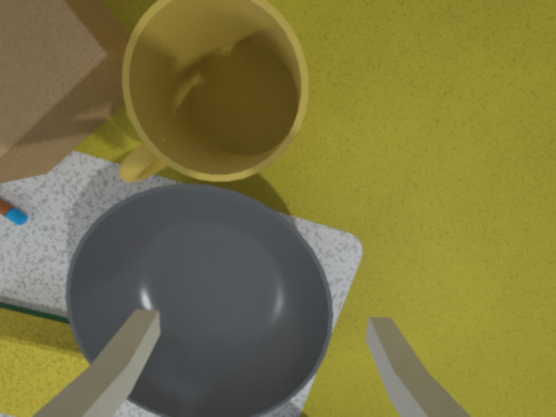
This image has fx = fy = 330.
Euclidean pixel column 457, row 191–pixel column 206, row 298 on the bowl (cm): 20.7
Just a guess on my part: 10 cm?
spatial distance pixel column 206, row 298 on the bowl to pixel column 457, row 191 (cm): 20.7
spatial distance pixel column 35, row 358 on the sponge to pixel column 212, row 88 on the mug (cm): 23.9
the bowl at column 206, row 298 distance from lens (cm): 26.7
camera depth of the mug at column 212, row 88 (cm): 22.7
